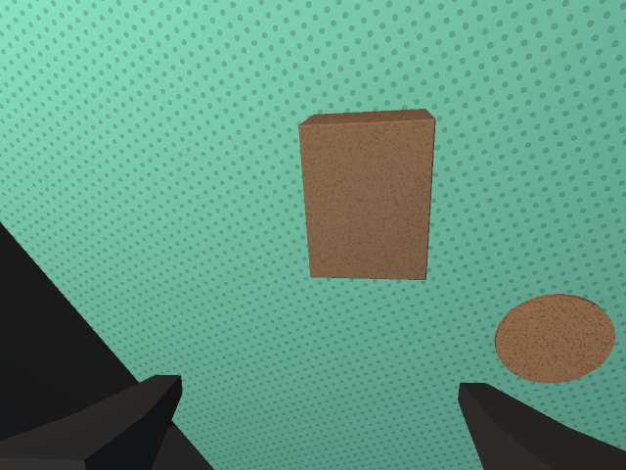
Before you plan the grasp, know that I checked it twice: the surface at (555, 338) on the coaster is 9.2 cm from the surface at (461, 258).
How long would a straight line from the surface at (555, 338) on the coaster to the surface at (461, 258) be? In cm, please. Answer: 9.2 cm, as you mentioned.
